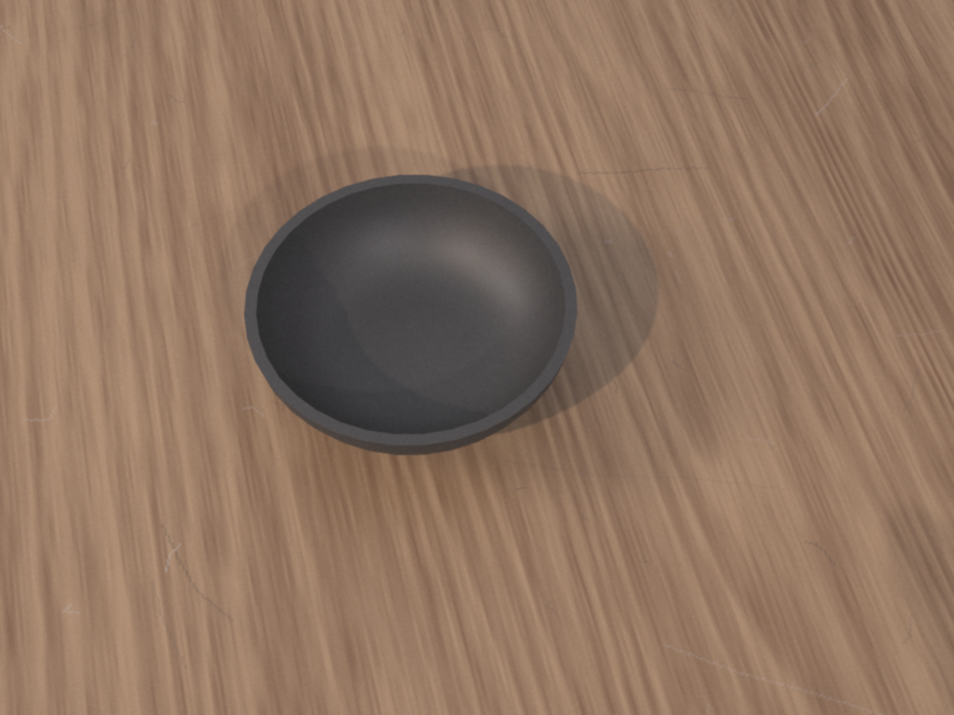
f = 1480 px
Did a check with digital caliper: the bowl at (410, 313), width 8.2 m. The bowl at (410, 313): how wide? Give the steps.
8.2 m can't be right, so I'll go by the picture.
Depth ≈ 36.5 cm
Endpoints: (244, 314), (576, 314)
Span in pixels = 576 - 244 = 332 px
Actual span = depth · span in pixels / focal length = 36.5 · 332 / 1480 = 8.2 cm
